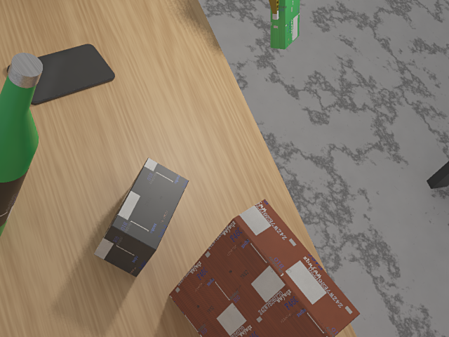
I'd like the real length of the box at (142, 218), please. 146 mm
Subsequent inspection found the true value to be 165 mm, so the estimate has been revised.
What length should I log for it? 165 mm
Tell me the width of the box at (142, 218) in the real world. 74 mm
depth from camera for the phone 1284 mm
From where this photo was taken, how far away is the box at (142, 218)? 1081 mm
